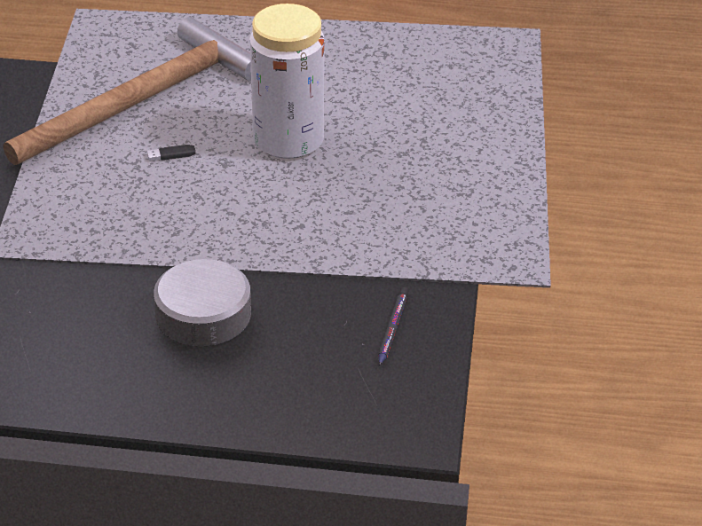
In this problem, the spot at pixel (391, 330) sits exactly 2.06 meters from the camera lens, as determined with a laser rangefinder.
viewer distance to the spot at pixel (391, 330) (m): 2.06
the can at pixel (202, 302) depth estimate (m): 2.04
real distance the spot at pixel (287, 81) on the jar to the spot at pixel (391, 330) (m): 0.39
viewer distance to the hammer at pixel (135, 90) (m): 2.4
